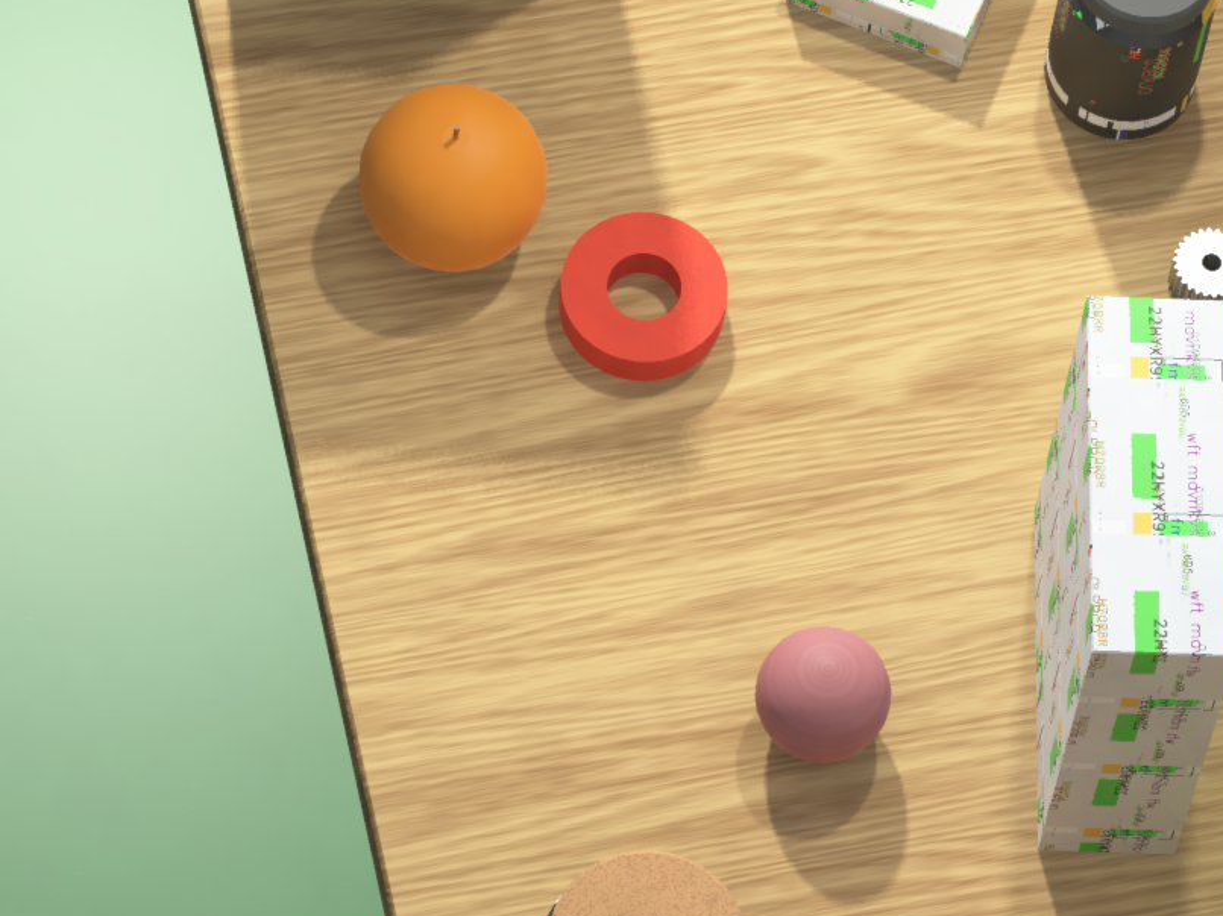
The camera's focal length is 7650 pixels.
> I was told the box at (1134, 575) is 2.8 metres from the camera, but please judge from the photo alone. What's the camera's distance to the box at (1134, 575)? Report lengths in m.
3.02
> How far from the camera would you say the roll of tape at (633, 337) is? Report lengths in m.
3.26
